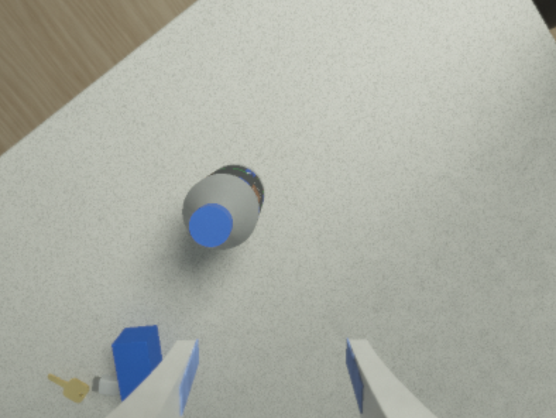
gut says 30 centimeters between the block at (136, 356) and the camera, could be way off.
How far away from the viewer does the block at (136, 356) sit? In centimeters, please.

47.4 centimeters

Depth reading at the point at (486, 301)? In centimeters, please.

49.5 centimeters

